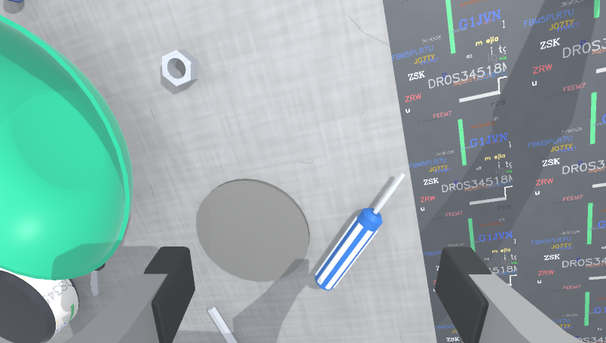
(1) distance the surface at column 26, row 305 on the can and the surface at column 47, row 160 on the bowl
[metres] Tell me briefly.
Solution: I get 0.13 metres.
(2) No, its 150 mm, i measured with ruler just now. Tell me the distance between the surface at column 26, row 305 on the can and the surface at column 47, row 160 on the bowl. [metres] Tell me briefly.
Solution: 0.15 metres
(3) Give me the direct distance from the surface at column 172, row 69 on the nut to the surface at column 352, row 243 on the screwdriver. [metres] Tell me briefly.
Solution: I get 0.19 metres.
